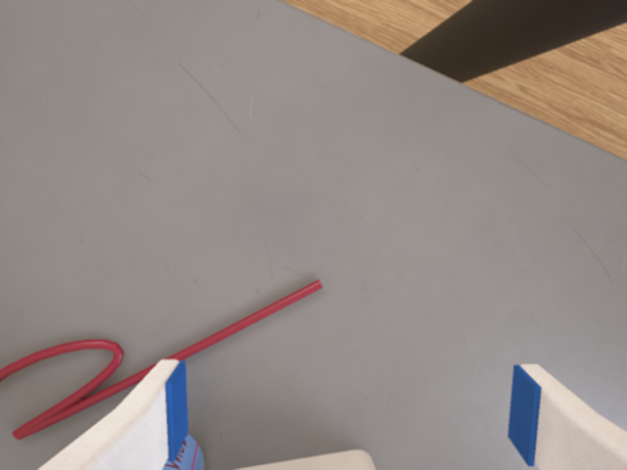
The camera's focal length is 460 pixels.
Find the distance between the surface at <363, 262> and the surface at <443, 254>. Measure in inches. ~1.9 inches.
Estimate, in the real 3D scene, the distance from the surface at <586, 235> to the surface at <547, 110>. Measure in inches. ~30.9 inches.
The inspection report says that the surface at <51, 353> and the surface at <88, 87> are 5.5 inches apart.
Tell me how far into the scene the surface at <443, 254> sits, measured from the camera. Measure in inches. ~10.6 inches.
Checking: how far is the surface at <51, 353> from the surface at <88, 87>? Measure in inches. 5.5 inches.
